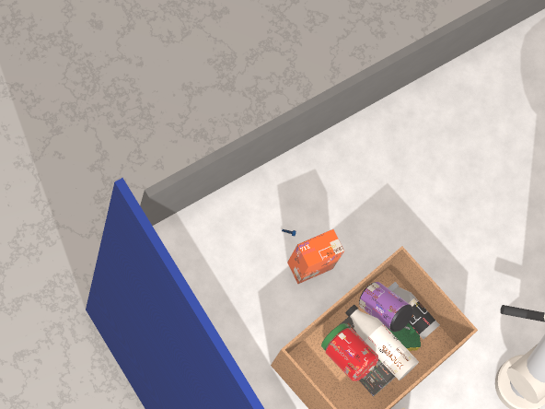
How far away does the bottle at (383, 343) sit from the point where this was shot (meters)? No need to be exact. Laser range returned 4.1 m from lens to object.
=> 4.1 m
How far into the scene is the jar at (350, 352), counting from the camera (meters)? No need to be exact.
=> 4 m
